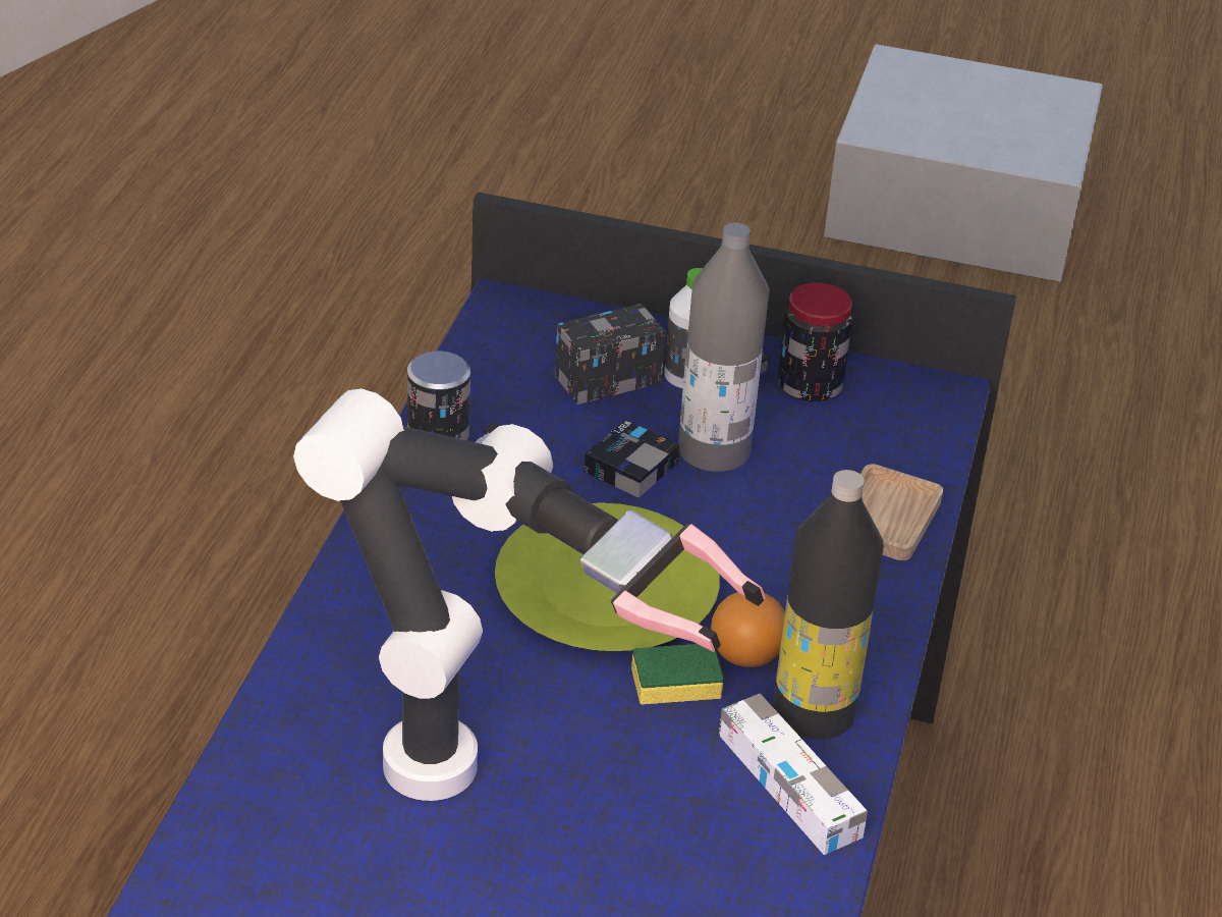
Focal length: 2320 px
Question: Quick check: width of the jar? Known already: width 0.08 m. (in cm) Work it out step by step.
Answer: Actual size: about 8.0 cm (as stated)
So the width is 8.0 cm.
